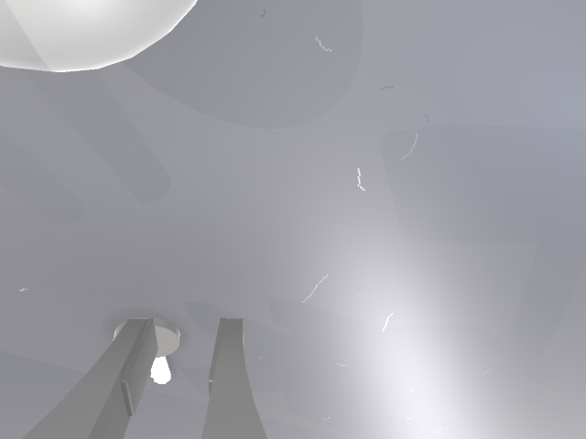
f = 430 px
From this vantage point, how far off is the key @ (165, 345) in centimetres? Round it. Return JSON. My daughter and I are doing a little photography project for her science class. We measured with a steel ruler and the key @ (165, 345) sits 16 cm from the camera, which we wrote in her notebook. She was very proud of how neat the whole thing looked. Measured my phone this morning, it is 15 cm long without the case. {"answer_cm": 16}
